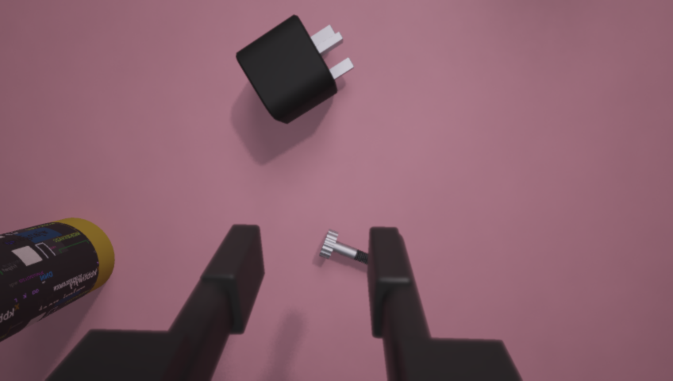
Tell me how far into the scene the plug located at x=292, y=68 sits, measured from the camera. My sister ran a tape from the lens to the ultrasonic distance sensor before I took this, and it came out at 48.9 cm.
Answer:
17.2 cm
